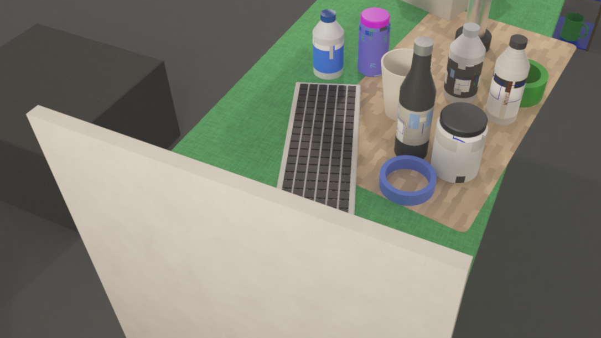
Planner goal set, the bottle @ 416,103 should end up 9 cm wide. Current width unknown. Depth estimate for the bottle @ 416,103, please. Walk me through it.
Physical size ≈ 5.8 cm
Edges: (399, 94), (435, 99)
Size in the image = √((435 - 399)² + (99 - 94)²) = 36 px
Focal length ≈ 600 px
Distance = focal length · physical size / size in the image = 600 · 5.8 / 36 = 96.7 cm
